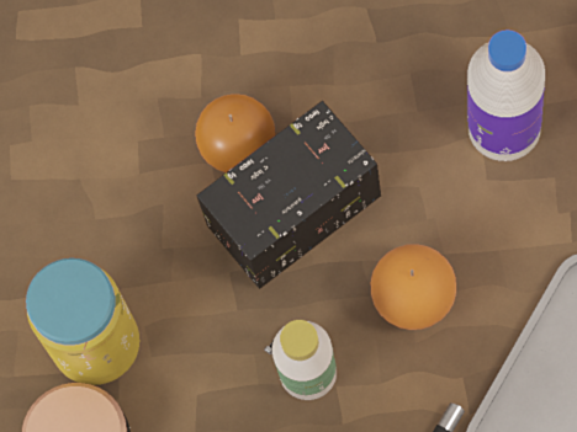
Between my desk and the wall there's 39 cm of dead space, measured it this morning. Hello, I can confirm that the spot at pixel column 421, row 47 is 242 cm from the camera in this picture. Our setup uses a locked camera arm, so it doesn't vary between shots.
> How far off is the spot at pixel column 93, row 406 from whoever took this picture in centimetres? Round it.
227
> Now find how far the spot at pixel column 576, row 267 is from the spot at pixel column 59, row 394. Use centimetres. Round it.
56
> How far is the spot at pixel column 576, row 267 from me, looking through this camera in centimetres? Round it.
232
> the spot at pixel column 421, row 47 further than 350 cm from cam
no
